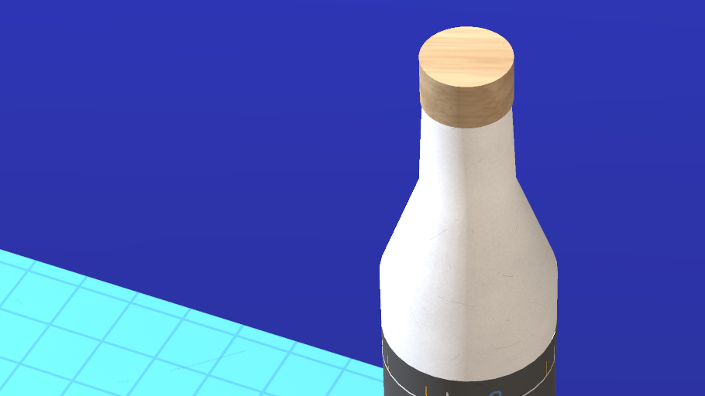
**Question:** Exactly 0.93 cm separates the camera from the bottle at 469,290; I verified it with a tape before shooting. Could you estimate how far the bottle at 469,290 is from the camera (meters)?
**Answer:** 0.93 cm can't be right. It looks like about 0.93 metres.

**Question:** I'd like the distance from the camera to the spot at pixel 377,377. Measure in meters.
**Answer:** 1.115 metres

